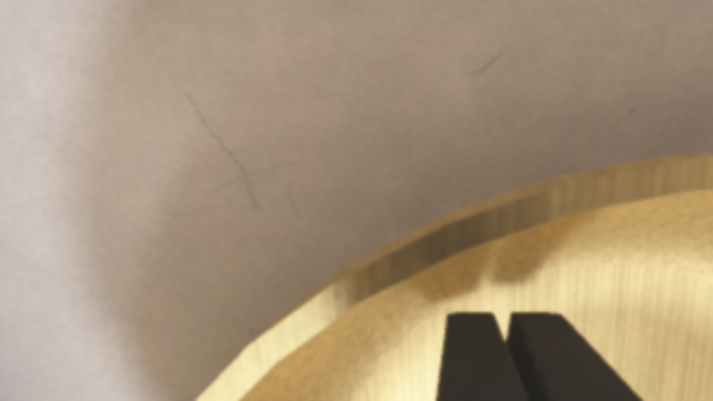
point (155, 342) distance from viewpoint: 4.3 in
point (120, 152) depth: 3.8 in
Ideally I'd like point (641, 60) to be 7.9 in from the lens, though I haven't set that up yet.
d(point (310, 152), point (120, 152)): 0.9 in
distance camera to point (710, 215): 3.7 in
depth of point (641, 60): 3.8 in
